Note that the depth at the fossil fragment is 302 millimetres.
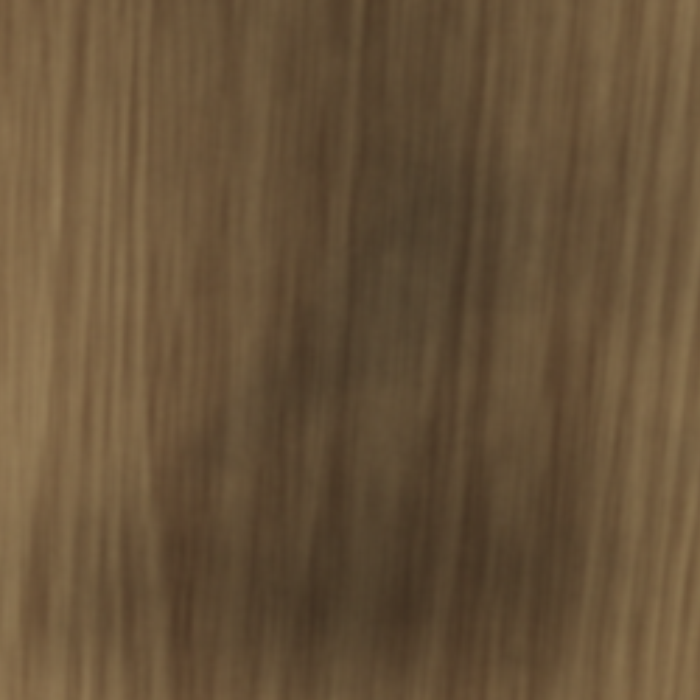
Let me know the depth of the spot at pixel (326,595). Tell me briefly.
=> The camera is 233 millimetres from the spot at pixel (326,595).
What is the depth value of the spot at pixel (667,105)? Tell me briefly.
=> Its depth is about 226 millimetres.
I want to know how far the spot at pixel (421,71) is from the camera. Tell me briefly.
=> The depth is 223 millimetres.
